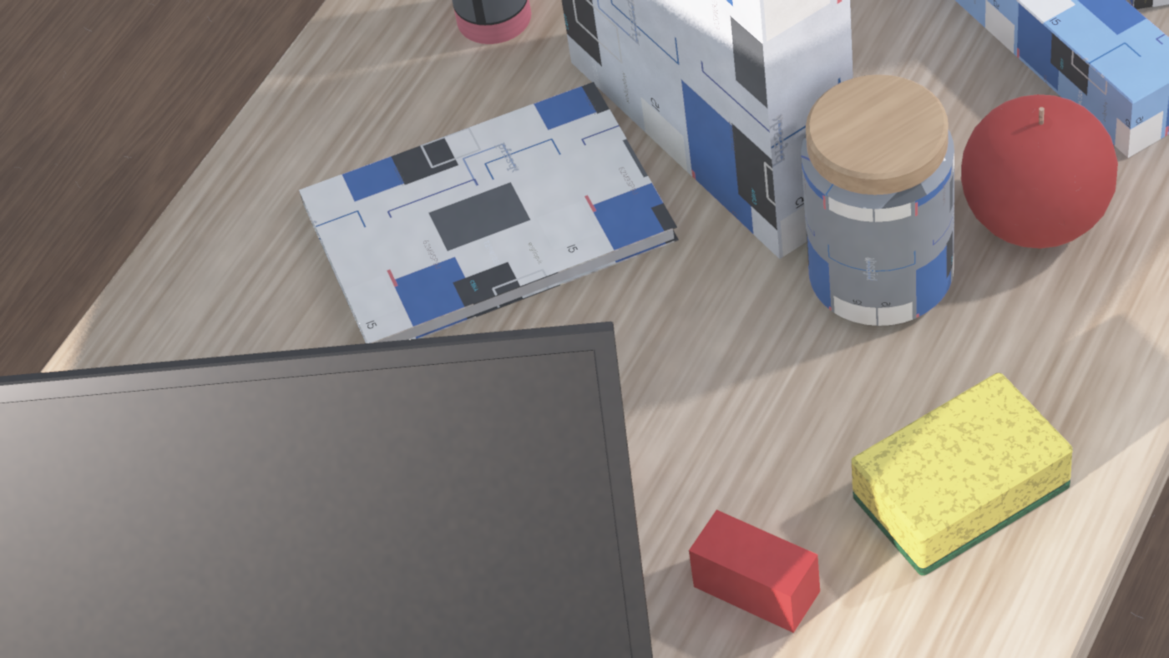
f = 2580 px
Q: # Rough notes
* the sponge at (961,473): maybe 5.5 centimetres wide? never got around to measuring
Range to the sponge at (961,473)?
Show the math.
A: Real size ≈ 6.4 cm
Edges: (927, 414), (998, 531)
Size in pixels = sqrt((998 - 927)^2 + (531 - 414)^2) = 137 px
Distance = focal length * real size / size in pixels = 2580 * 6.4 / 137 = 120.5 cm
